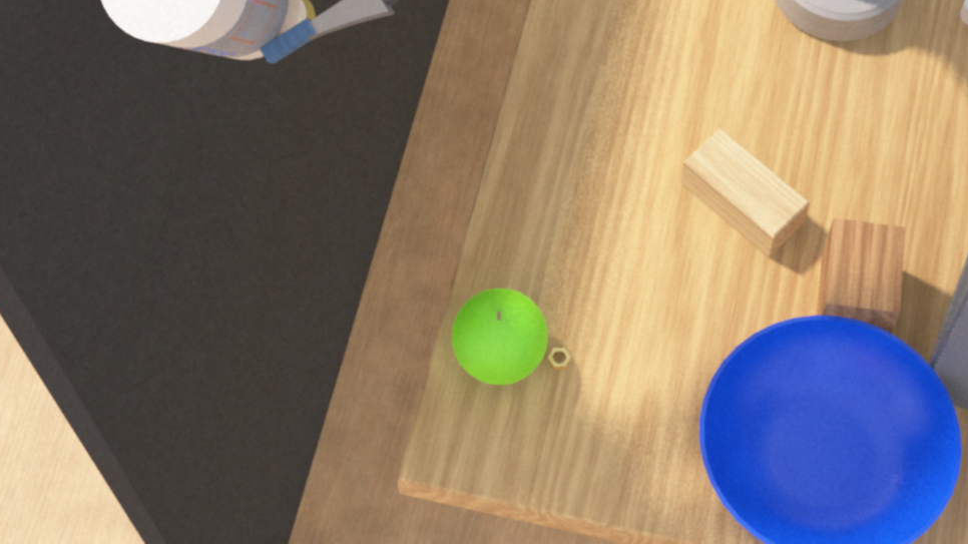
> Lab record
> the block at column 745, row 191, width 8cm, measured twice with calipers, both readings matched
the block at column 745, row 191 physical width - 8cm.
